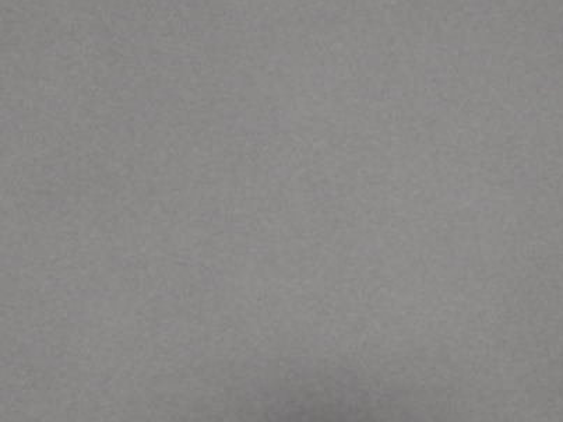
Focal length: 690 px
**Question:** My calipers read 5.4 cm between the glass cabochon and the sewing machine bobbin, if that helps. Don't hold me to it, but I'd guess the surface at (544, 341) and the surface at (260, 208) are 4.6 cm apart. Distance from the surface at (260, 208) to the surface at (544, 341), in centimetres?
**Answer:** 5.6 cm.

